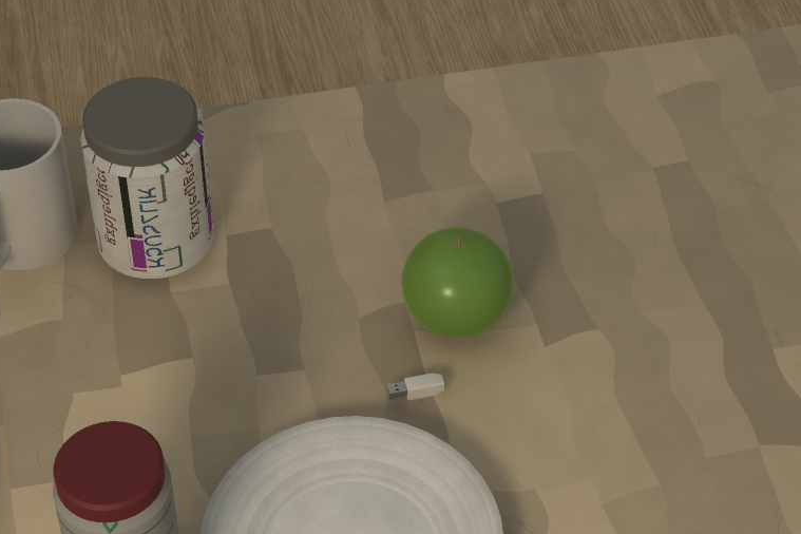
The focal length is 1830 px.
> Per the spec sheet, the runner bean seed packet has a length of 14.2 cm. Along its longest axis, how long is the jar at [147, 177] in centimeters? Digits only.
13.8
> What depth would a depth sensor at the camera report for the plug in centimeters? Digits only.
118.7
